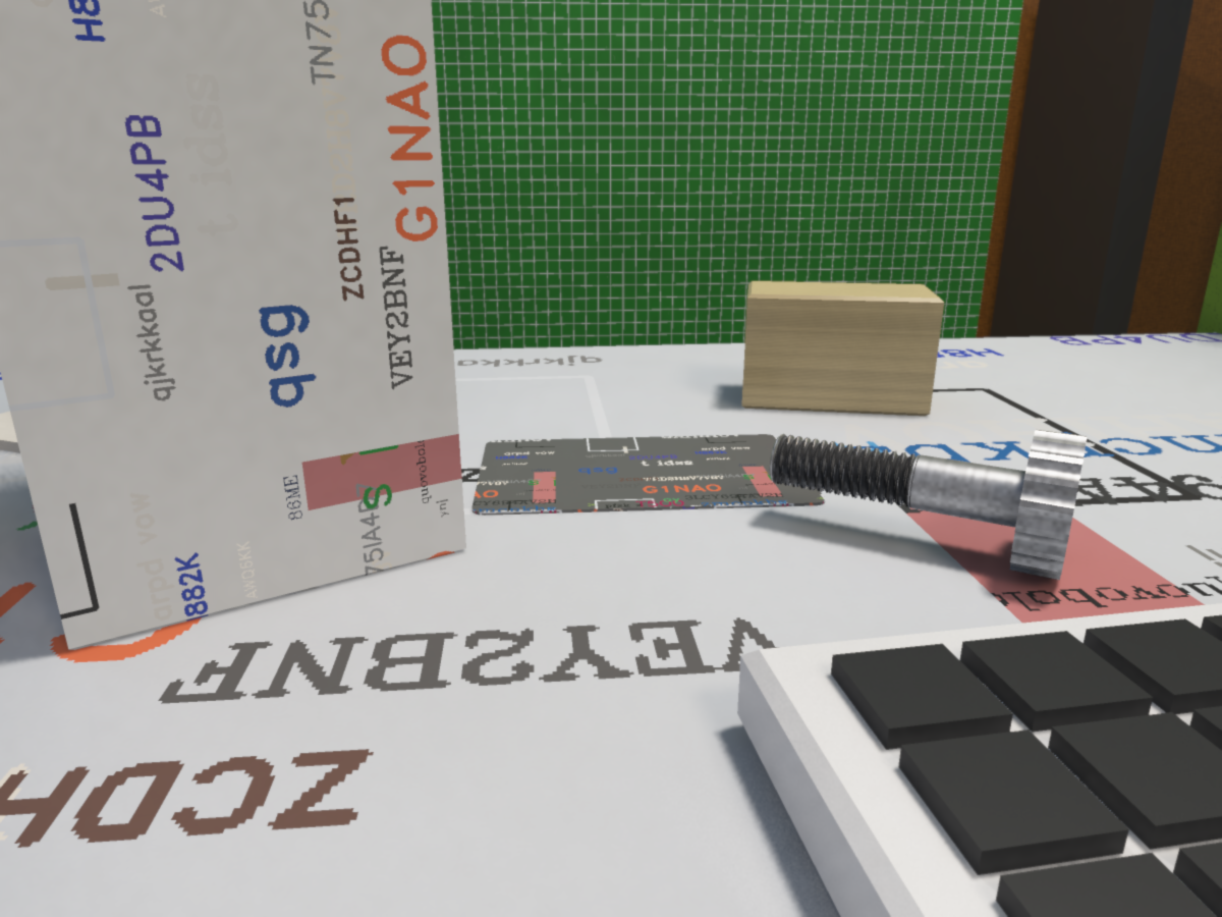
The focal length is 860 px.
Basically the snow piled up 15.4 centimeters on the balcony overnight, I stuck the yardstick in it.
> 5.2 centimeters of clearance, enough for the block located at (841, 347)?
Yes
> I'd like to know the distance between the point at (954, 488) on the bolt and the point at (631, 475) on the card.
approx 8.2 centimeters
